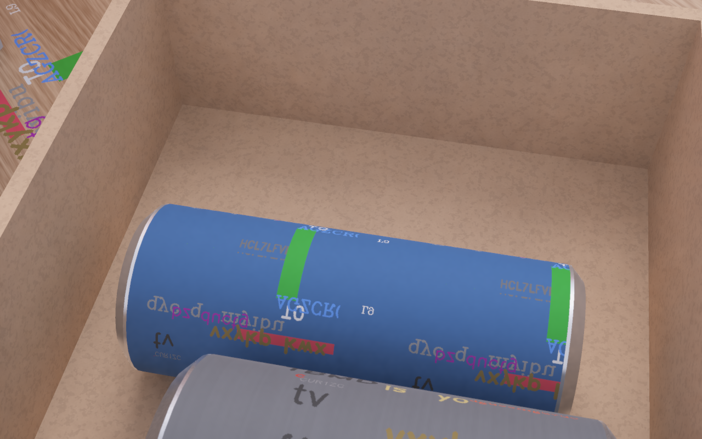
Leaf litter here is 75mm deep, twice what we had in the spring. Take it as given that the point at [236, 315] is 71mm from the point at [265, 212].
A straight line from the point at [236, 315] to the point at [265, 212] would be 71mm long.
